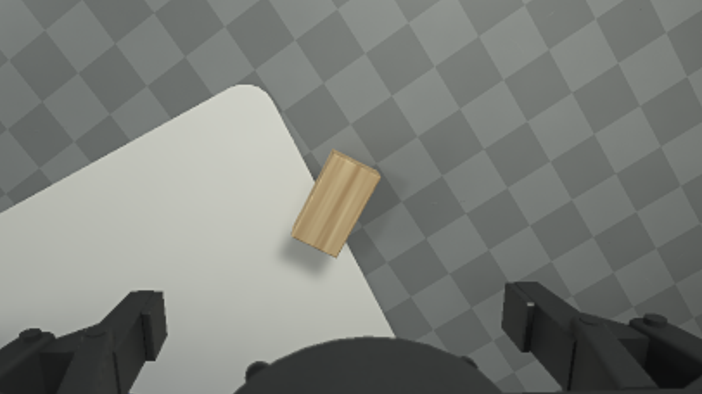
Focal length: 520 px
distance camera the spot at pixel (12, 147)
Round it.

about 28 cm

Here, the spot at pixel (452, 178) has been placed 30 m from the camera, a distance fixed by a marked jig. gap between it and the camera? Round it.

About 30 cm, going by the photo. Is 30 m a typo?

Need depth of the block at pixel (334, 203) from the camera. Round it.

about 28 cm

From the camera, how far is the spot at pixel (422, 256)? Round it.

about 31 cm

